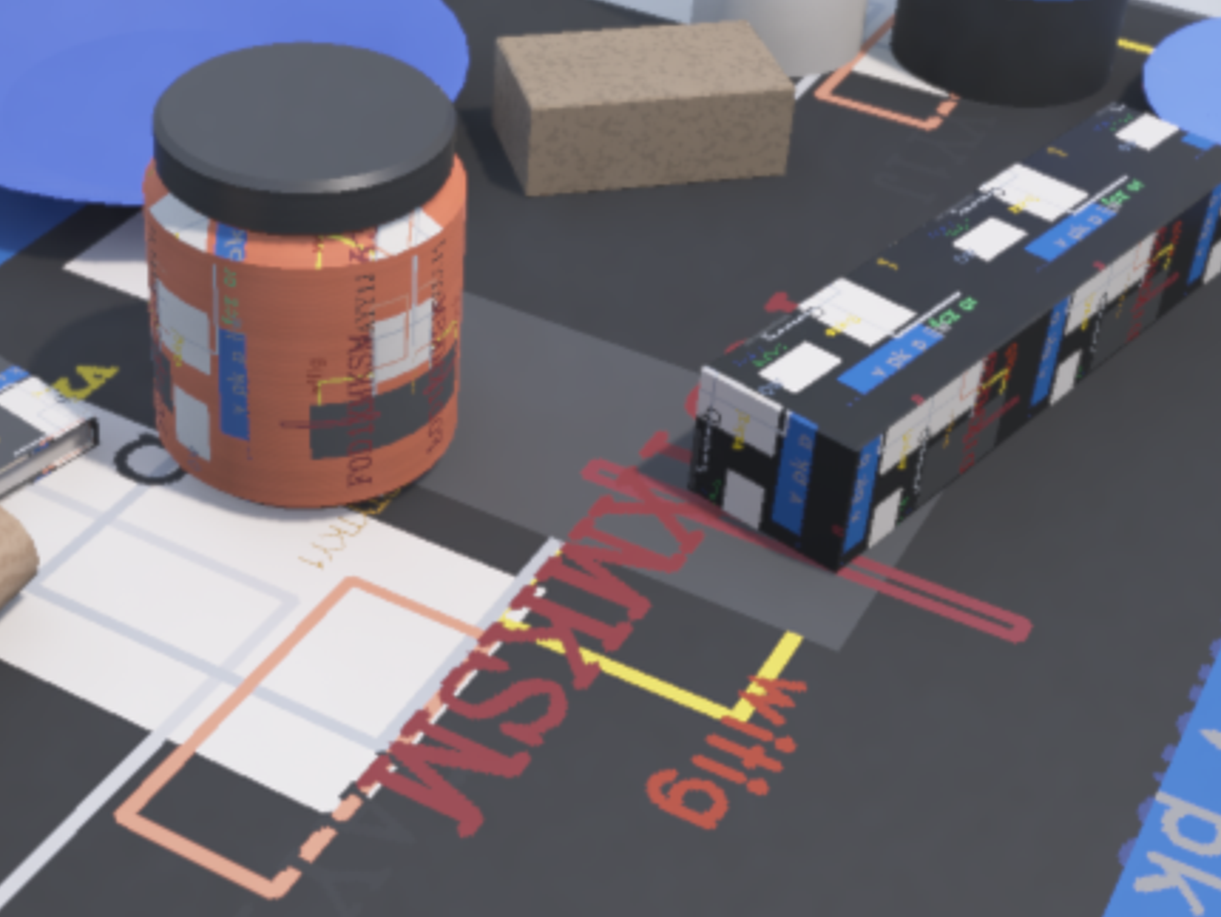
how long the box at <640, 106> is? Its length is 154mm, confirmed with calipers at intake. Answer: No need to estimate: it's 154mm.
